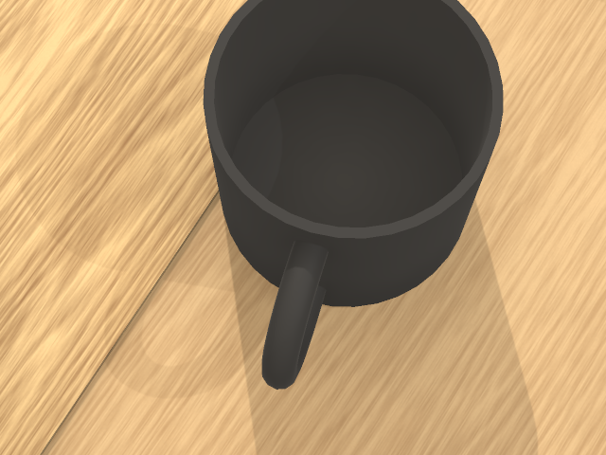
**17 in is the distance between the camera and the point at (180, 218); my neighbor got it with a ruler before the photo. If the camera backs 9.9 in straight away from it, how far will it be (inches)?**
26.9

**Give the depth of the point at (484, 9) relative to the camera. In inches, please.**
18

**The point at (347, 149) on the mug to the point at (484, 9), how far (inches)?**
2.9

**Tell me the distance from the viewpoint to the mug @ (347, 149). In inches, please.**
17.1

